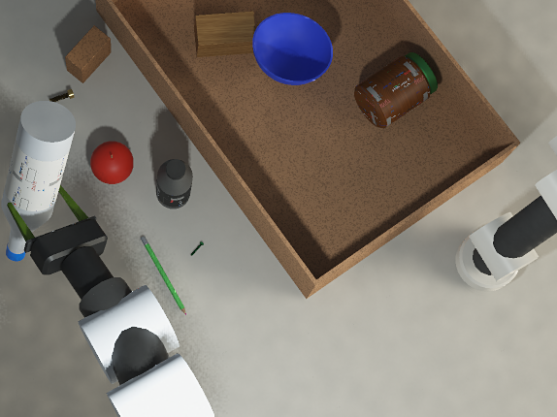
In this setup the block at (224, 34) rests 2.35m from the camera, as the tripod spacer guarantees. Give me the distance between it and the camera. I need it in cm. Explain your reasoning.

Distance = 235.0 cm (as stated)
So the depth is 235.0 cm.
